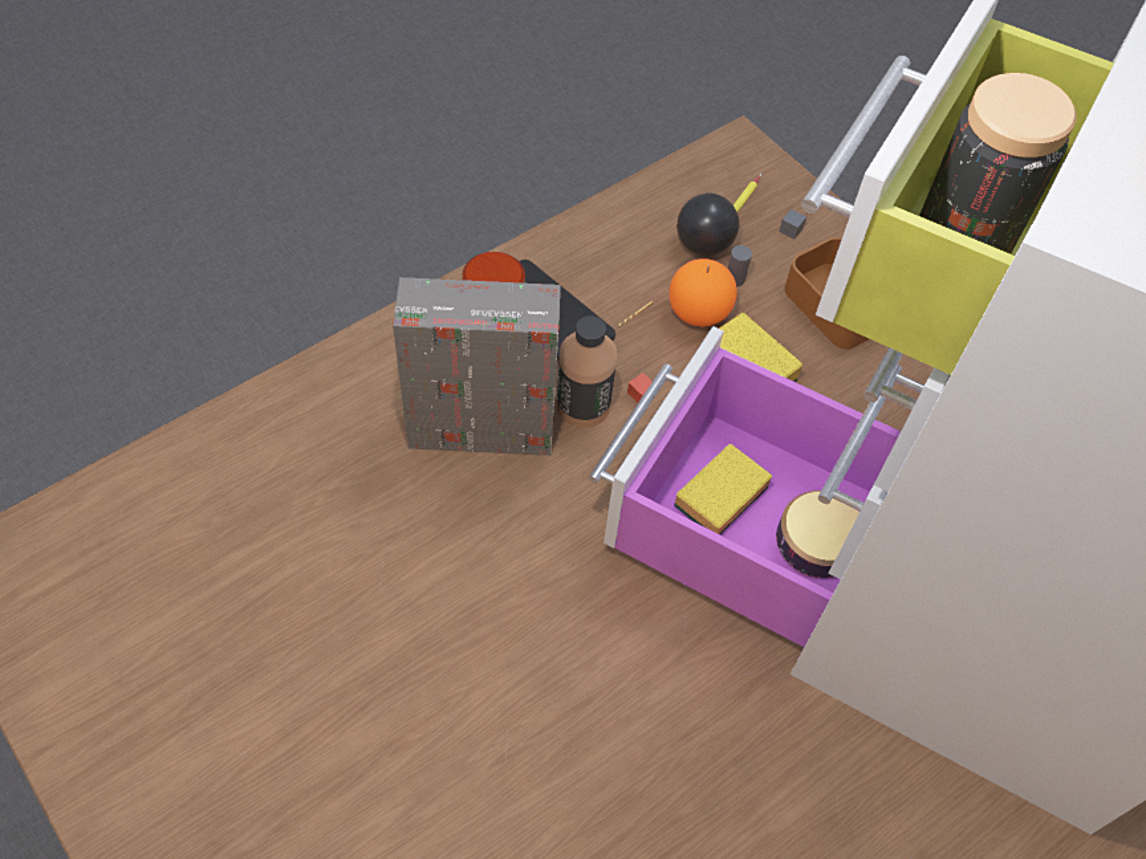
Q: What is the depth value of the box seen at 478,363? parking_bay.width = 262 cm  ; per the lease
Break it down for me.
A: Real size ≈ 15.1 cm
Endpoints: (398, 362), (555, 370)
Size in pixels = √((555 - 398)² + (370 - 362)²) = 157 px
Focal length ≈ 1200 px
Depth = focal length · real size / size in pixels = 1200 · 15.1 / 157 = 115.4 cm
